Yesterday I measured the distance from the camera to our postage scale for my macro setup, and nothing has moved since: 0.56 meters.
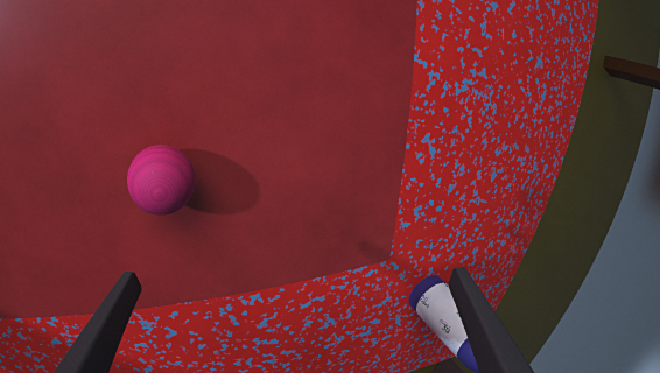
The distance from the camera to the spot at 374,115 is 0.232 meters.
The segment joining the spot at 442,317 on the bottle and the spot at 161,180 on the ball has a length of 0.271 meters.
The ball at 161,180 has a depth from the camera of 0.151 meters.
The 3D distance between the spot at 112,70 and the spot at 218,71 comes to 0.064 meters.
